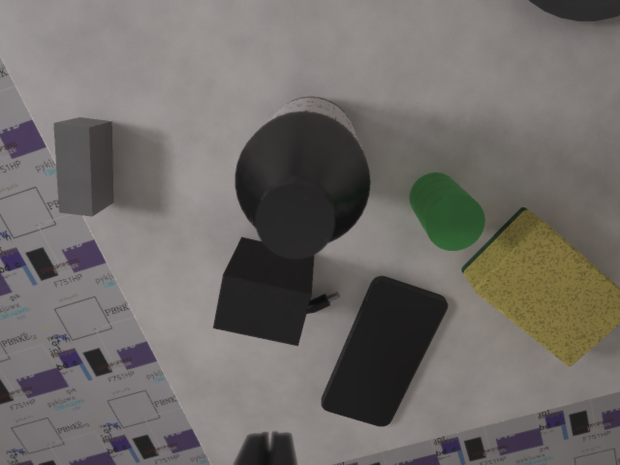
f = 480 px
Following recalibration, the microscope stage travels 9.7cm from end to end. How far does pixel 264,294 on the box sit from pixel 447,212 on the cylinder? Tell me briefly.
It comes to 13.3cm.

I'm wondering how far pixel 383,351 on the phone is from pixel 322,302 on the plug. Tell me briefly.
Looks like 7.2cm.

